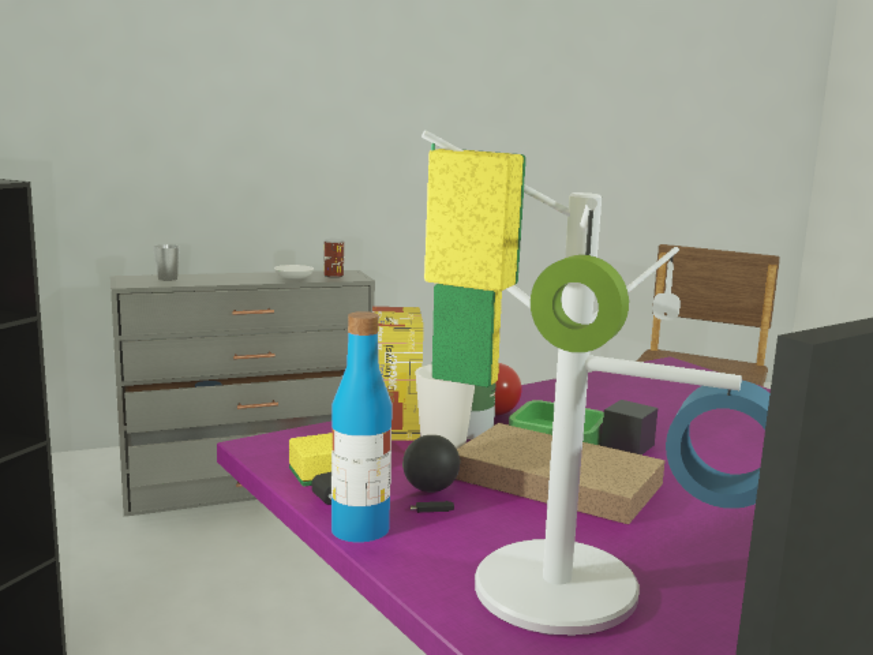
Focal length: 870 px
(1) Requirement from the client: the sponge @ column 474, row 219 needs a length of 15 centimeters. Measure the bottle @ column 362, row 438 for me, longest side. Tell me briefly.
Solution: About 23.6 centimeters, I think.
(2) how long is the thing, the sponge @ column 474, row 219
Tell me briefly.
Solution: Around 10.8 centimeters long.
